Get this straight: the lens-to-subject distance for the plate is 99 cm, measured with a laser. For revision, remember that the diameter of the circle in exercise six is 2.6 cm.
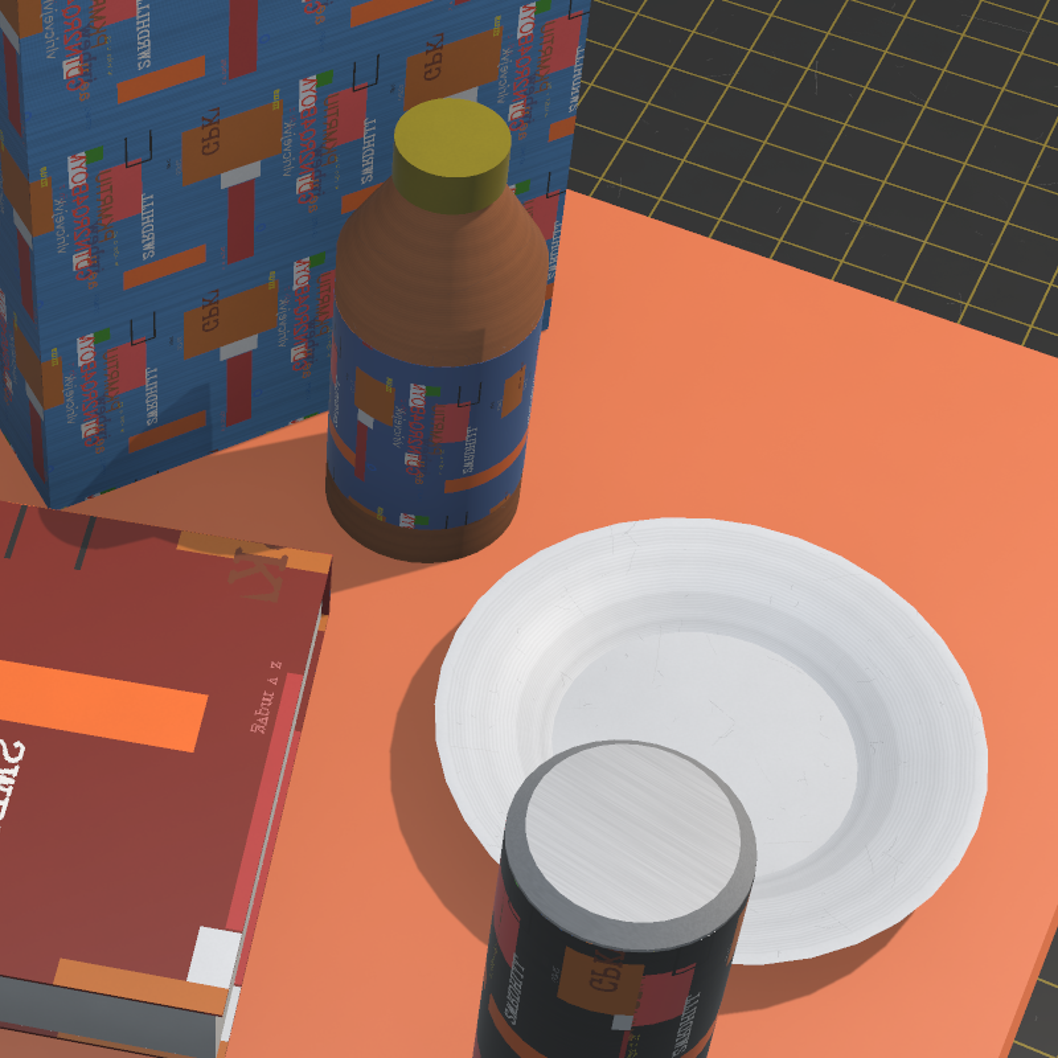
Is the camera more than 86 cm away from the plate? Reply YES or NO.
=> YES
